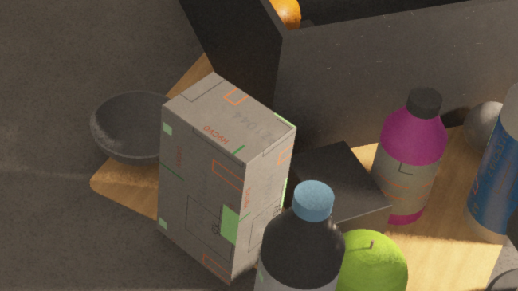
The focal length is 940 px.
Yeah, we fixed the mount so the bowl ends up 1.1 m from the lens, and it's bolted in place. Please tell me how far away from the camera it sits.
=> That's 1.1 m.
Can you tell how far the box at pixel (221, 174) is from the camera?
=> 0.863 m.
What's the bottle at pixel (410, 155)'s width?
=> 0.065 m
